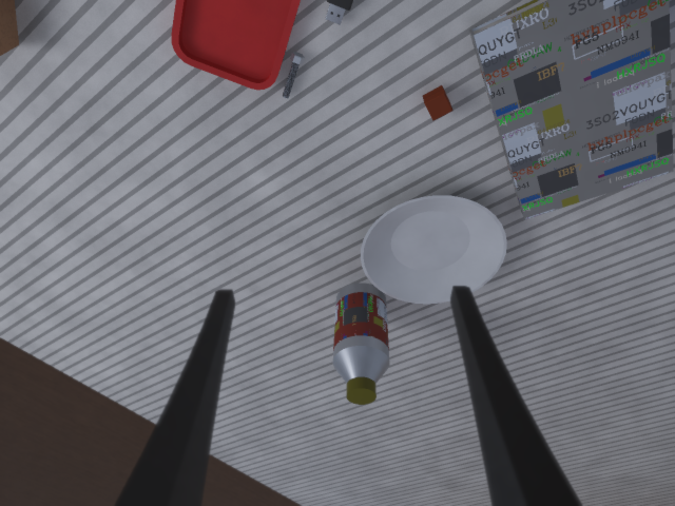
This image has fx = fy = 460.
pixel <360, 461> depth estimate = 33in
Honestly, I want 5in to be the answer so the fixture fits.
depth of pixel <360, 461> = 33in
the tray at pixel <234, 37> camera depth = 14in
